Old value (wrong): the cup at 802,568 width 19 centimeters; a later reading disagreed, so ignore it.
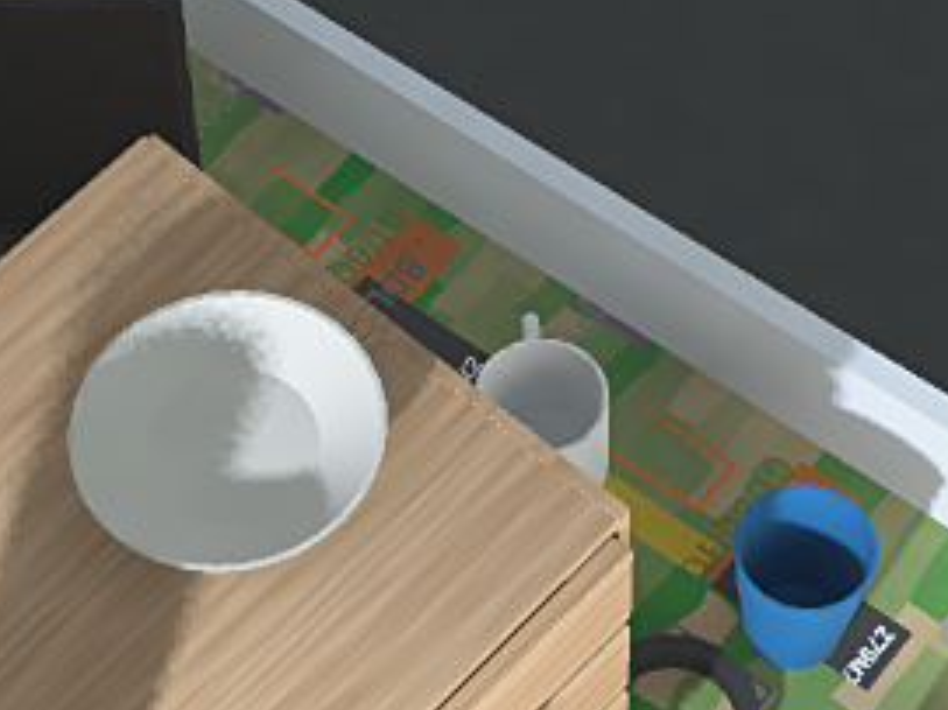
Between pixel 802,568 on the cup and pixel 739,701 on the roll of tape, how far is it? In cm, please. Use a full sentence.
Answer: The segment joining pixel 739,701 on the roll of tape and pixel 802,568 on the cup has a length of 10 cm.
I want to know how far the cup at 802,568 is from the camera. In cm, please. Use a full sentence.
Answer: The distance from the camera to the cup at 802,568 is 155 cm.
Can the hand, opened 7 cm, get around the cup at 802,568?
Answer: no
